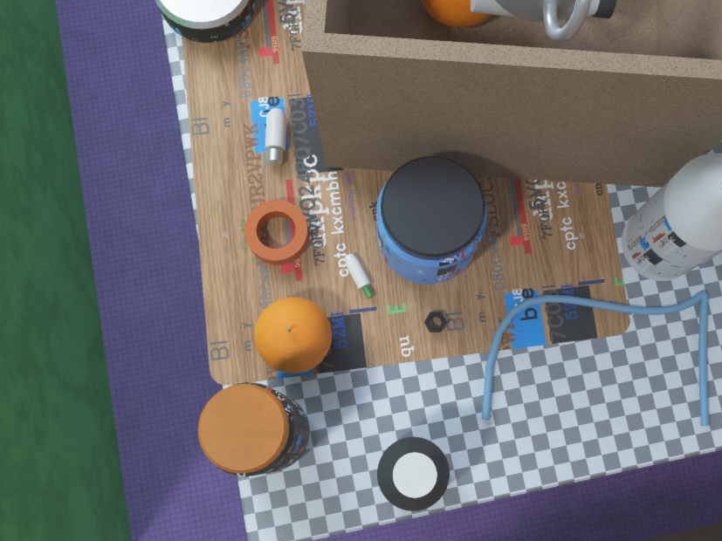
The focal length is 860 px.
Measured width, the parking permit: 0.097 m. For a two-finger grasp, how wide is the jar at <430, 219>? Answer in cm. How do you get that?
Depth ≈ 64.4 cm
Edge pixels: (376, 220), (486, 220)
Size in the image = 486 - 376 = 110 px
Real size = depth · size in the image / focal length = 64.4 · 110 / 860 = 8.2 cm
